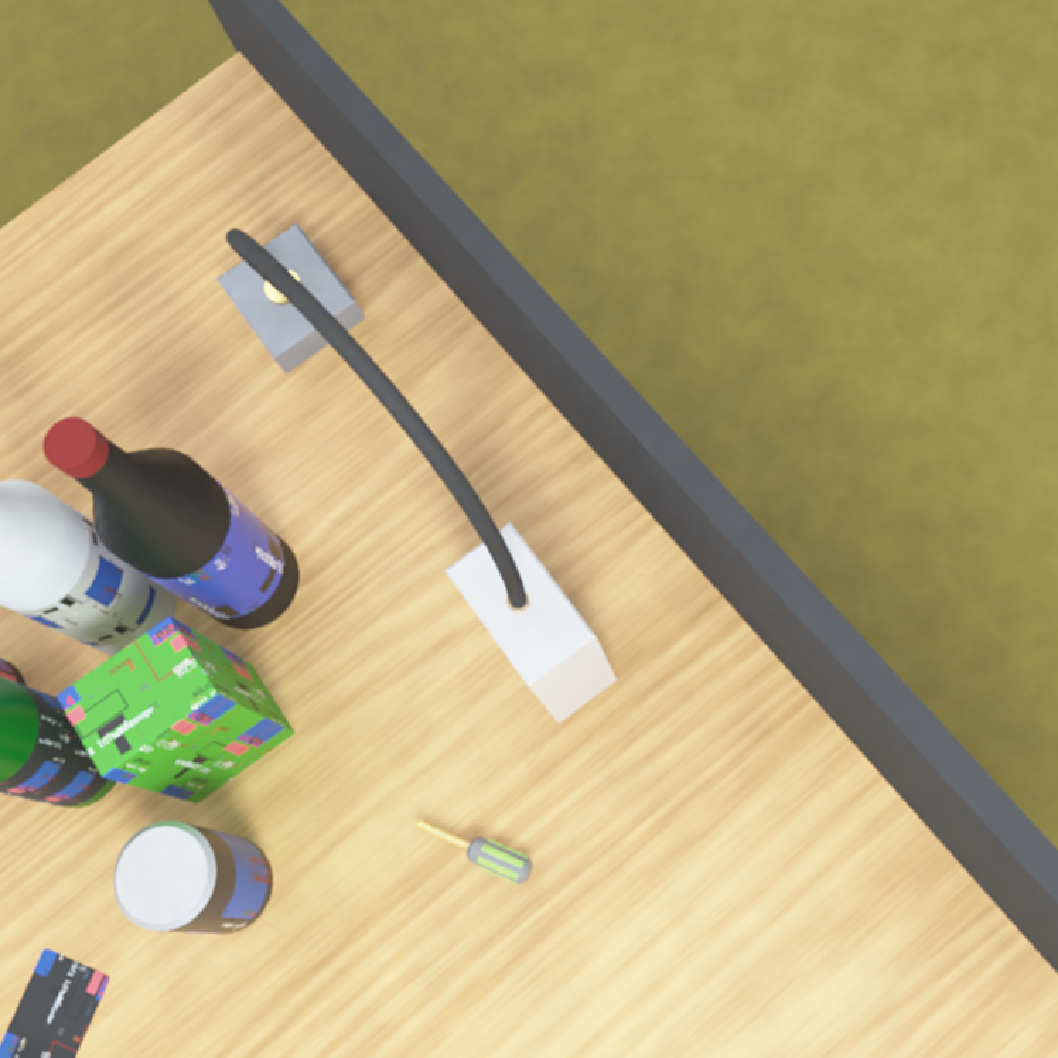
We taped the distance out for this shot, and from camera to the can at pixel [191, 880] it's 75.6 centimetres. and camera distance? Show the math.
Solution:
Depth = 75.6 cm (from the question)
There's nothing to calculate: the depth is 75.6 cm.
